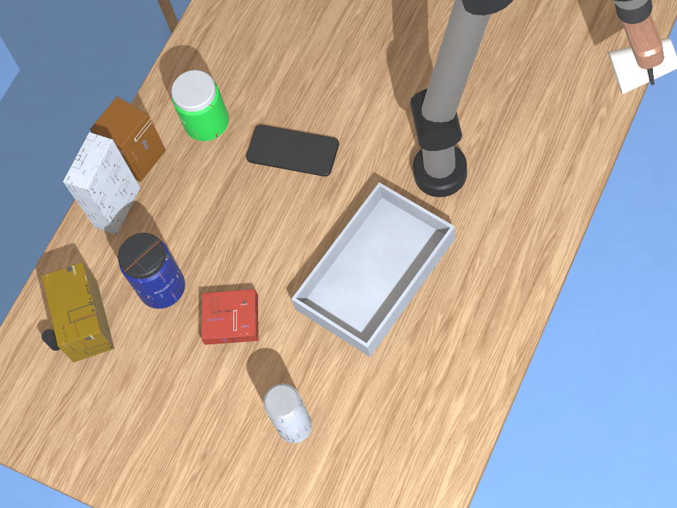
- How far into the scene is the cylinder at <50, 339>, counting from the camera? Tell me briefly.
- It's 1.94 meters away.
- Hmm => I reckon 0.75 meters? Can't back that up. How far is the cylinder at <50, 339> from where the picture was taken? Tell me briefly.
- Looks like 1.94 meters.
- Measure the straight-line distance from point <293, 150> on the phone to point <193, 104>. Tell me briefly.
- roughly 0.18 meters
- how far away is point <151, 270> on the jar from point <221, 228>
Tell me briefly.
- Around 0.2 meters, point to point.
